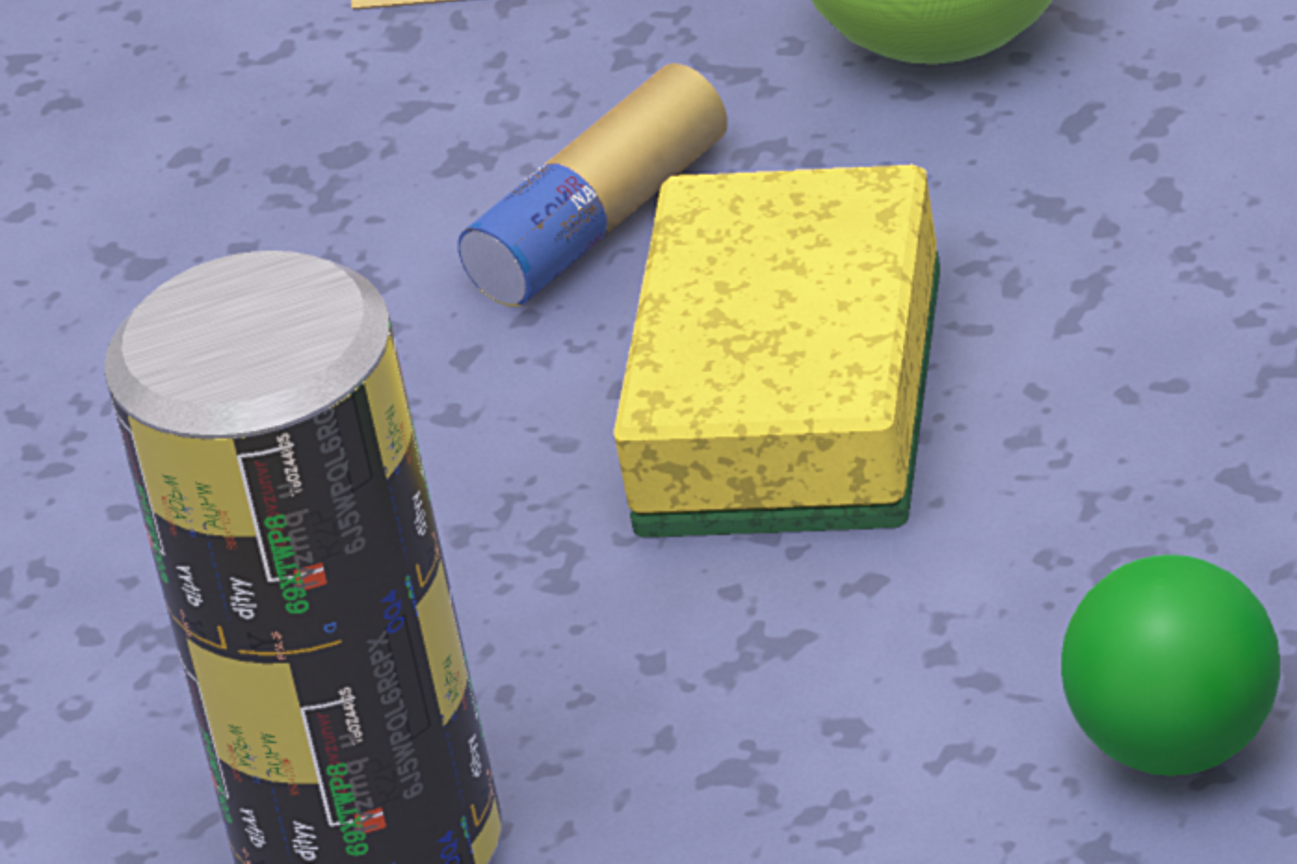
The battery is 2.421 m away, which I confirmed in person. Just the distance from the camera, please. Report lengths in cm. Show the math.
Distance from the camera = 242.1 cm (given)
No estimate is needed, so the answer is 242.1 cm.
